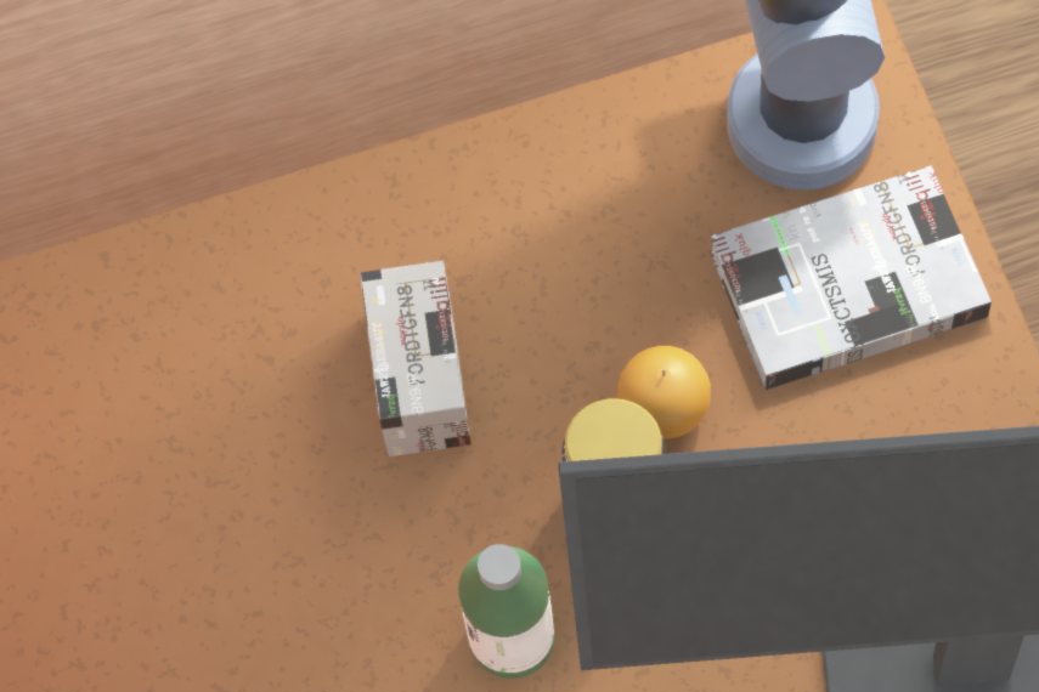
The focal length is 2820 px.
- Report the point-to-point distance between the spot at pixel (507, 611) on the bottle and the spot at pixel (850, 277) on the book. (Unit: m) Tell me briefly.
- Looks like 0.42 metres.
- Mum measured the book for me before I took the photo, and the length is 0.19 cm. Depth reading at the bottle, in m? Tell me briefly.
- About 2.01 metres.
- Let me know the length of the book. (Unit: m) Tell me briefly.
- I think there's been a mix-up: it looks like 0.19 metres, not 0.19 cm.
